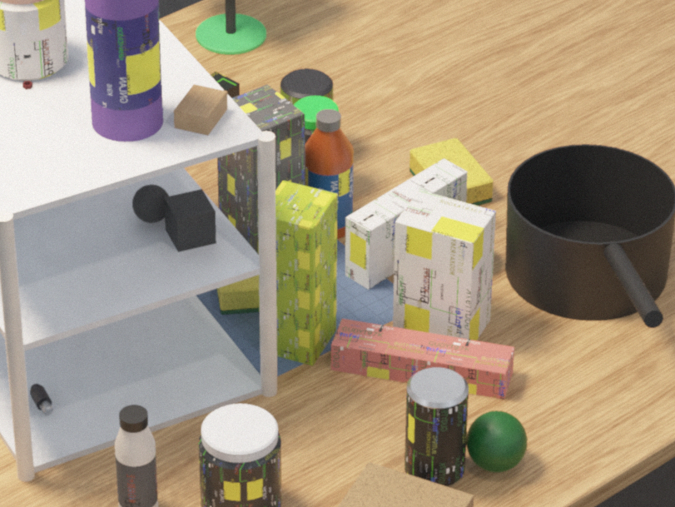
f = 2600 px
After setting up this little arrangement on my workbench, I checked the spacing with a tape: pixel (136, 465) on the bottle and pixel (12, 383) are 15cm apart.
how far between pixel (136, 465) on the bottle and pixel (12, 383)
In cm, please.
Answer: It's 15 centimetres, as stated.
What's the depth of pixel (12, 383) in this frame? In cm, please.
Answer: That's 262 centimetres.
